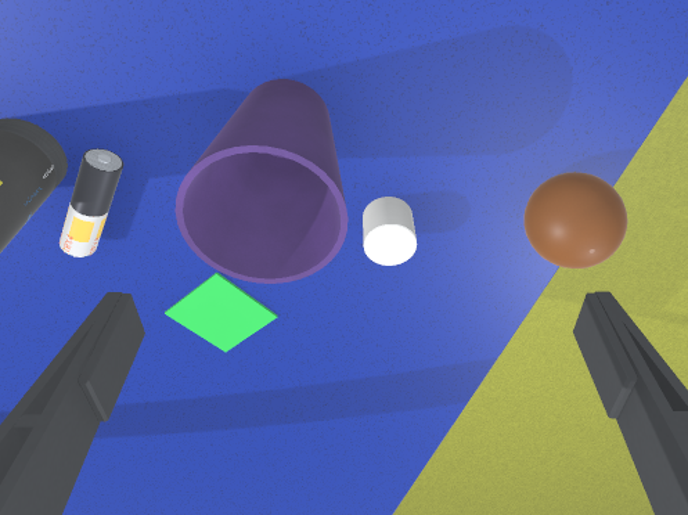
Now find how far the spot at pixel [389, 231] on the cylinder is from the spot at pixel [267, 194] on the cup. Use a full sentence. The Euclidean distance from the spot at pixel [267, 194] on the cup to the spot at pixel [389, 231] on the cylinder measures 2.9 in.
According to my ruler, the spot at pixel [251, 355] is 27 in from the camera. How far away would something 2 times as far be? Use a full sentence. That comes to 54 in.
